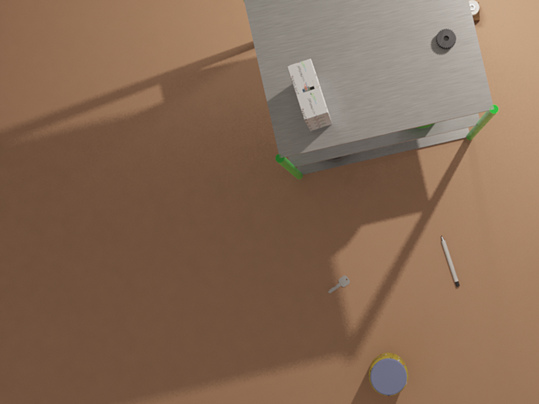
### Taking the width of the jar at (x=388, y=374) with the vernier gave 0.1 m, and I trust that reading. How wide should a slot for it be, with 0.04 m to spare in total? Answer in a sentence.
That comes to 0.14 m.

